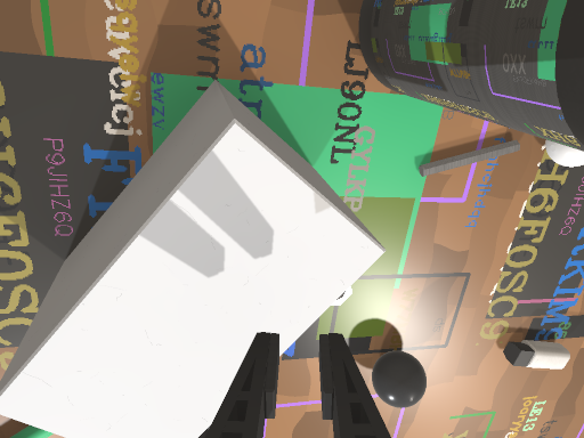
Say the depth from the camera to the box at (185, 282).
The box at (185, 282) sits about 123 mm away.
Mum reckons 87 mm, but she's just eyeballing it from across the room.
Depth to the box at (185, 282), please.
About 123 mm from the camera.
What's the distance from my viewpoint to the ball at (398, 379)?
255 mm, roughly.
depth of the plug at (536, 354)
Somewhere near 296 mm.
